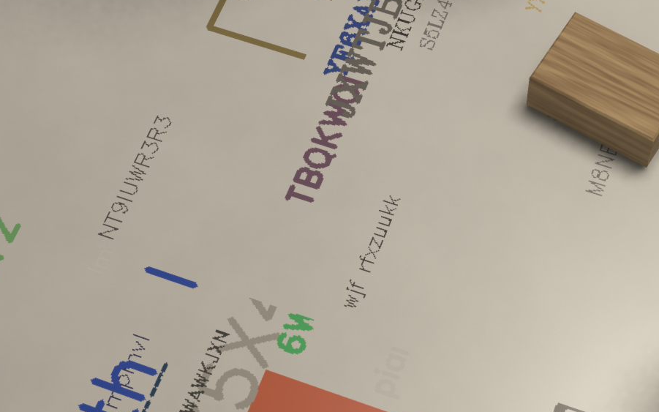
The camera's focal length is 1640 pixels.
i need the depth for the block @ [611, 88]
760 millimetres
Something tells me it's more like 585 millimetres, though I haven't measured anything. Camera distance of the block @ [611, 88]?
760 millimetres
